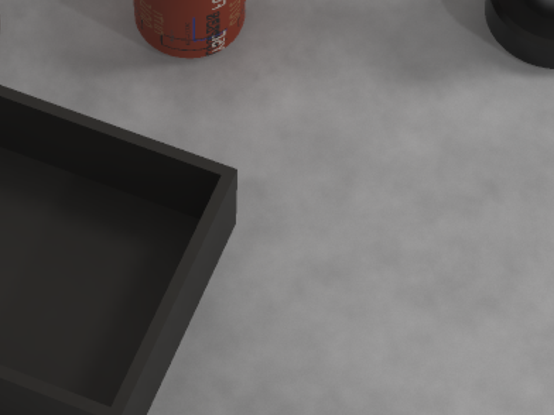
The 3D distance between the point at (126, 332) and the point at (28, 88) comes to 0.21 meters.
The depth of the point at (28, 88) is 1.51 meters.
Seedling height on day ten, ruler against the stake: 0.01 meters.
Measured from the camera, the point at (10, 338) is 1.41 meters away.
